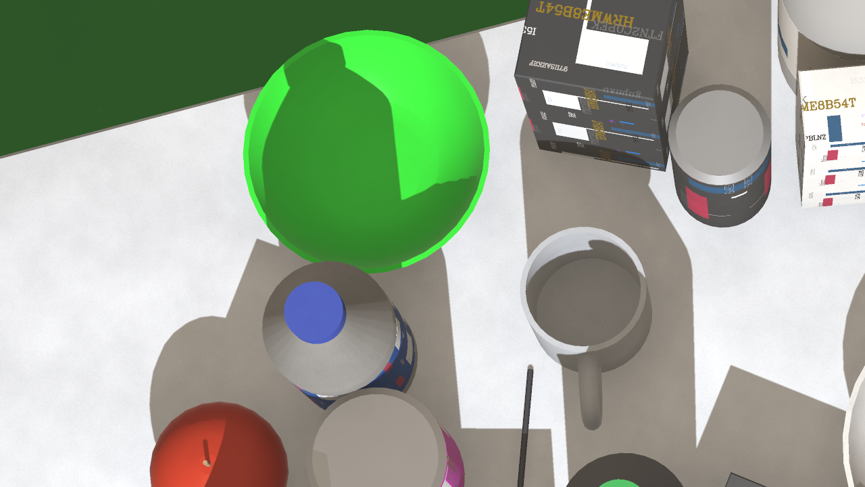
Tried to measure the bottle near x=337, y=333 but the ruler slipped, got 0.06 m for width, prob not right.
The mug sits 1.8 m from the camera.
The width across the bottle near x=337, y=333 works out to 0.07 m.
